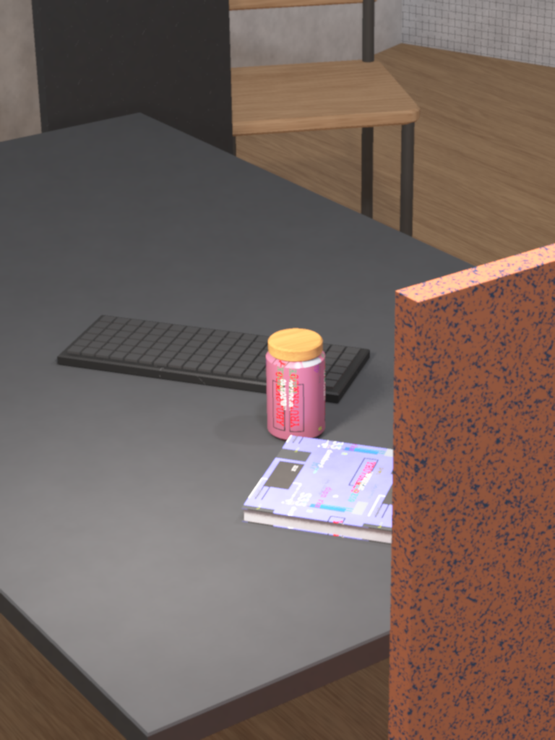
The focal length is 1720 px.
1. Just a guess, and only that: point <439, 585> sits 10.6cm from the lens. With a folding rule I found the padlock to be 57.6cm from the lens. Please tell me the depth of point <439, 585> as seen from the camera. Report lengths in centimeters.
103.7cm
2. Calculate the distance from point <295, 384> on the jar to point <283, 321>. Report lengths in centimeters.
34.4cm
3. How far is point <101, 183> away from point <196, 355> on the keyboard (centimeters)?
70.2cm
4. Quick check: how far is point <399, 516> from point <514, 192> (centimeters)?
353.8cm
